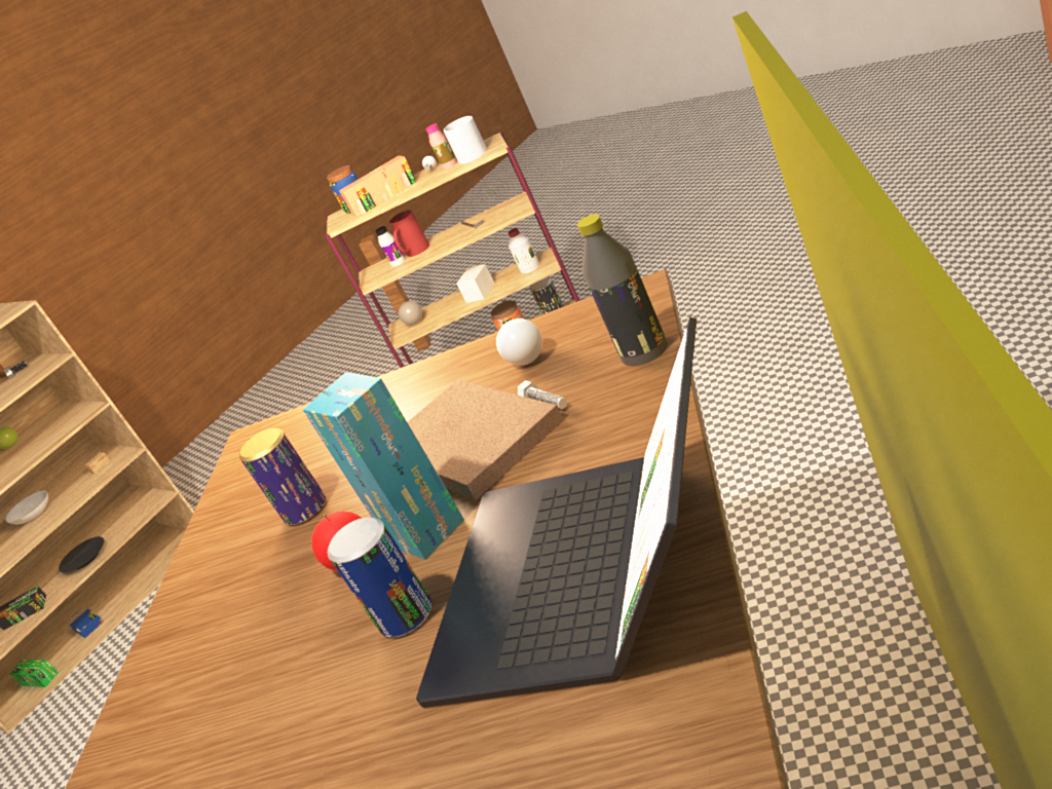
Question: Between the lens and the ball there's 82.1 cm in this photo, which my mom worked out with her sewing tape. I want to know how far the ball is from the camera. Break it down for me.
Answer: Distance from the camera ≈ 82.1 cm, as given
So the depth is 82.1 cm.
